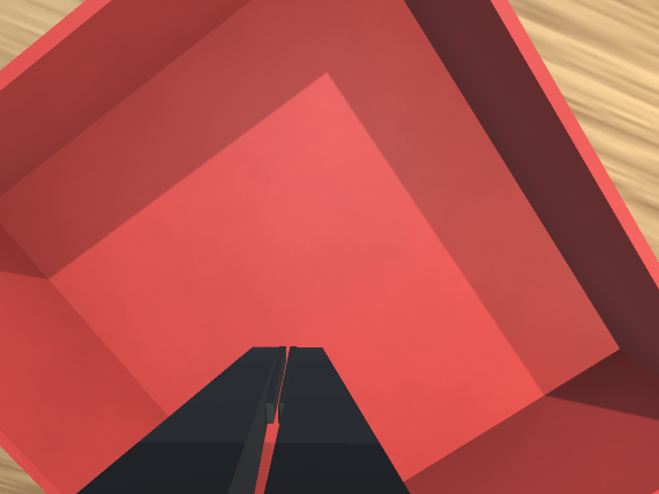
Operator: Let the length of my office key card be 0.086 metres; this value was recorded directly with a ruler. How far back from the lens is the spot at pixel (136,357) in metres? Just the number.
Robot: 0.252
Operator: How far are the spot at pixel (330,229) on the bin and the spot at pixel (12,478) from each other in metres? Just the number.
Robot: 0.224
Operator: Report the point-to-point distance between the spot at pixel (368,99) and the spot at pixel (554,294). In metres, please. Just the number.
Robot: 0.134
